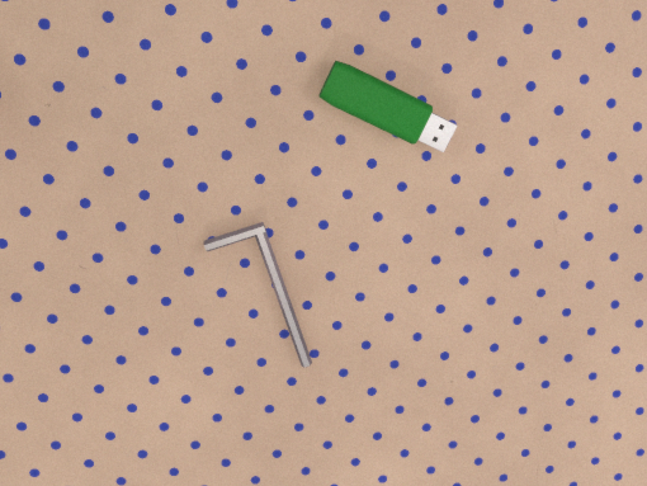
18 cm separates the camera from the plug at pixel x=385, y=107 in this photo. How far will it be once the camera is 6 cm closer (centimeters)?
12 cm.

